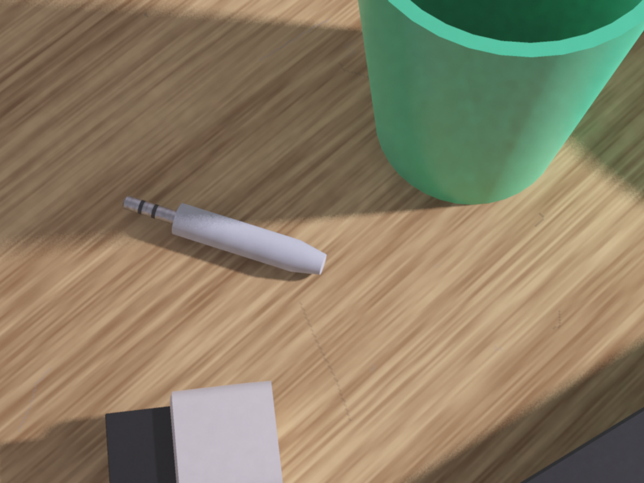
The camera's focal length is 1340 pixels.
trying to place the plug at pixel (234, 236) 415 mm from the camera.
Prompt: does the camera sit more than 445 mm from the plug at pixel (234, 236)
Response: no

